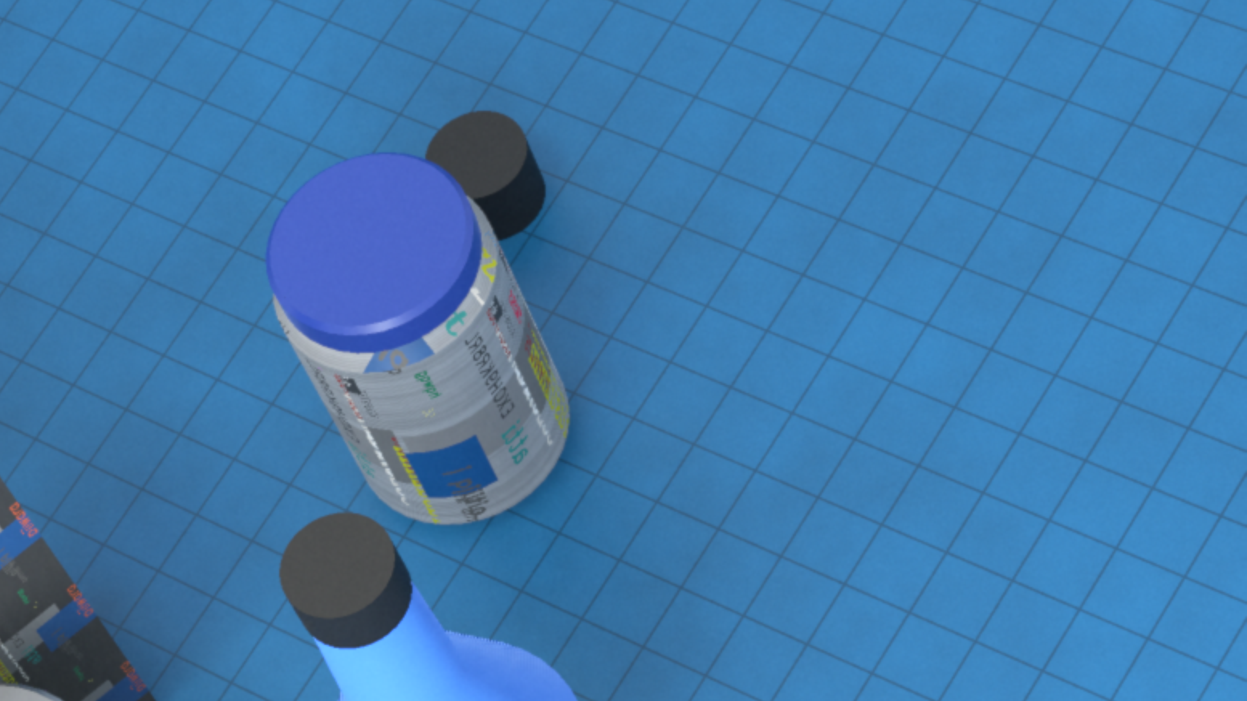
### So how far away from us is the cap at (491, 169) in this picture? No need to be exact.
about 1.5 m

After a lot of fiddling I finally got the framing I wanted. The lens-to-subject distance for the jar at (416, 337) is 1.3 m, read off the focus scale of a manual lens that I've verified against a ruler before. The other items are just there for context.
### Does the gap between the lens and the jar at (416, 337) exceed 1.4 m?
no

